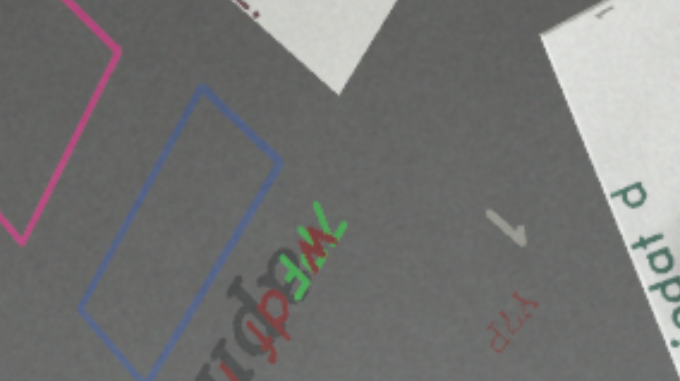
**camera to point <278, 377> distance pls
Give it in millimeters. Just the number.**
237

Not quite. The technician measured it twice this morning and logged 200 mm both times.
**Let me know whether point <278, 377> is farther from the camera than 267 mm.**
No

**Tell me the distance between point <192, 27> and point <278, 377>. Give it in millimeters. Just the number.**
84

